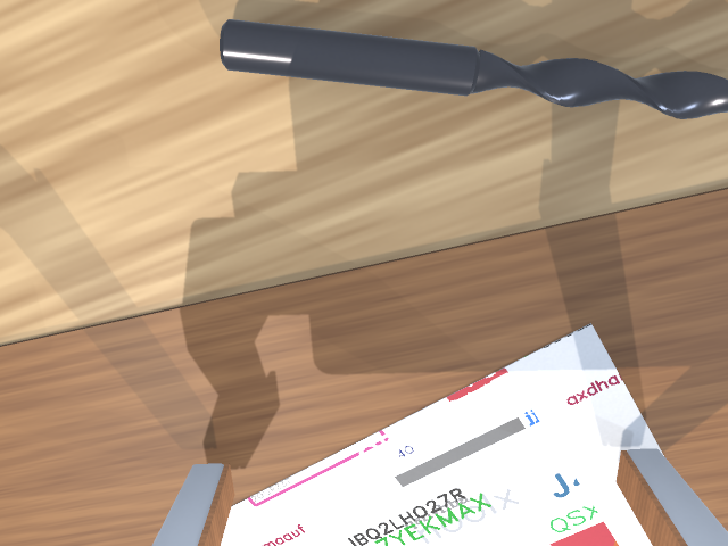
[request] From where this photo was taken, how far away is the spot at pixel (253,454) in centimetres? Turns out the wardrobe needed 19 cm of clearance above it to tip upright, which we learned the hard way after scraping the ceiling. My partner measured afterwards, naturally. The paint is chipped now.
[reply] 13.2 cm
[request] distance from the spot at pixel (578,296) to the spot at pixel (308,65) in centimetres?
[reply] 6.9 cm
